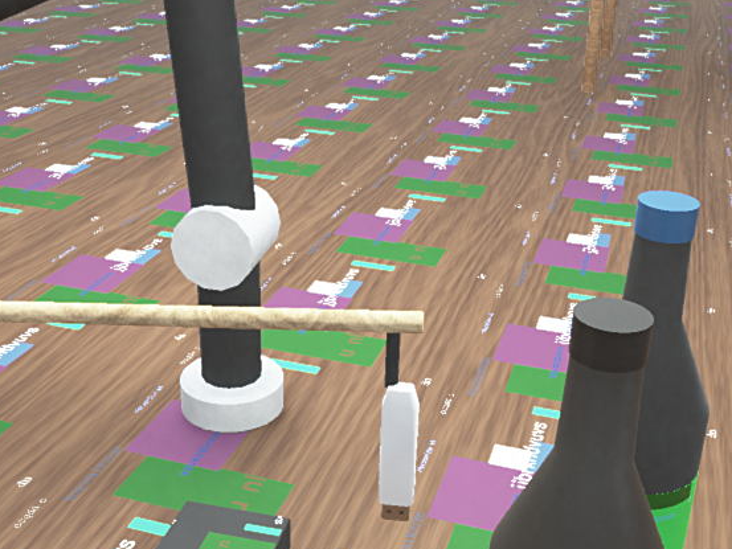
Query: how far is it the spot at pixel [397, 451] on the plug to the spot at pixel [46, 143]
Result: Roughly 141.1 cm.
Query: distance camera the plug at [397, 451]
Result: Roughly 28.1 cm.
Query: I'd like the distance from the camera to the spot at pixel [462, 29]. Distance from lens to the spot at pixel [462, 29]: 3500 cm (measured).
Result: I think there's been a mix-up: it looks like 259.9 cm, not 3500 cm.
